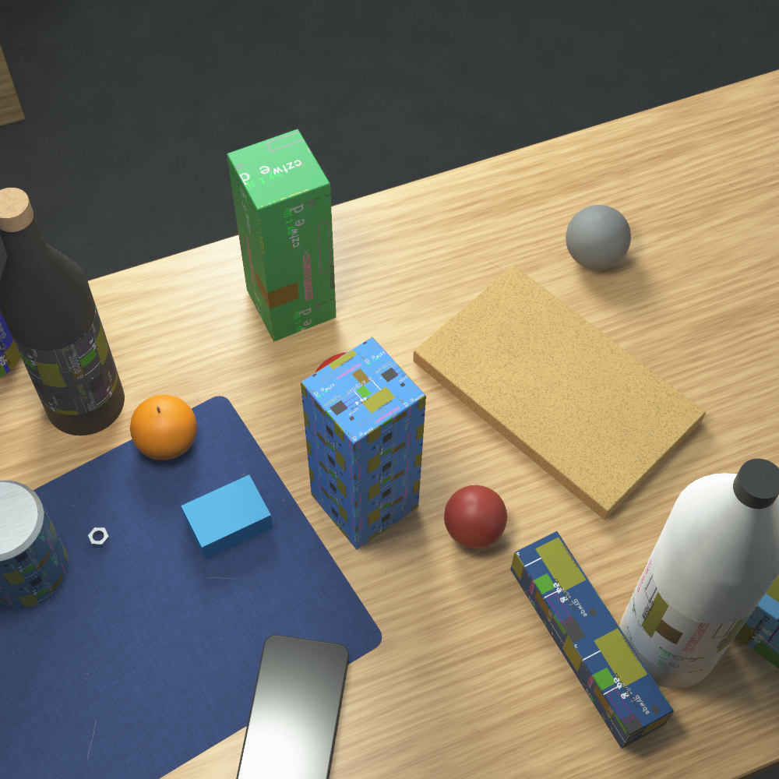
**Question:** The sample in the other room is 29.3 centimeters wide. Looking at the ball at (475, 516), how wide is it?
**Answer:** 5.5 centimeters

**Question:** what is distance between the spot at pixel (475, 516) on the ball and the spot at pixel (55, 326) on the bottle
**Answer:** 39.3 centimeters

